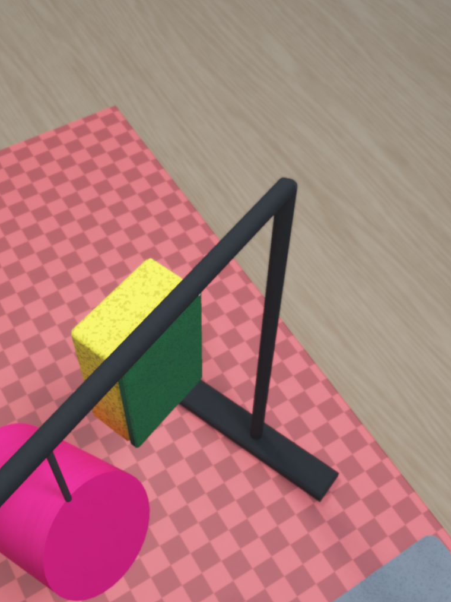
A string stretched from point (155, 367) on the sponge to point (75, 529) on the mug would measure 3.8 inches.
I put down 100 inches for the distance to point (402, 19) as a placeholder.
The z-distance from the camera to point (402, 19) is 97.8 inches.
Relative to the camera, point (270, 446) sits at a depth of 27.3 inches.
